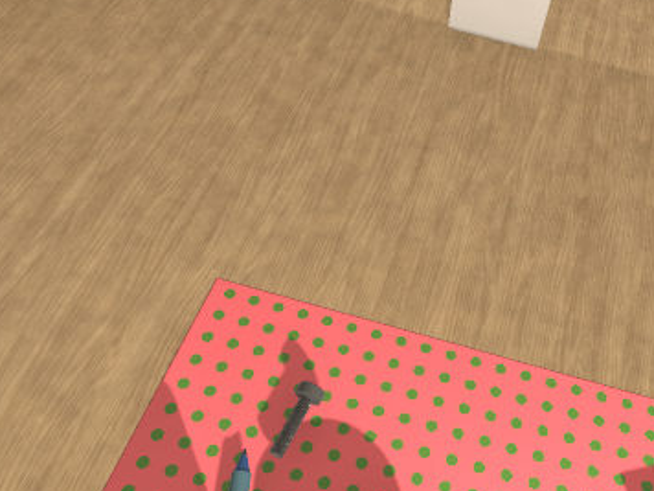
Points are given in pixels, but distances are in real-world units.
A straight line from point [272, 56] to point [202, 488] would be 1480 millimeters long.
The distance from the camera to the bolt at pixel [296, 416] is 386 millimeters.
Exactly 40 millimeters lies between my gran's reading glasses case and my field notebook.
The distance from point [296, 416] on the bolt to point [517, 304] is 922 millimeters.
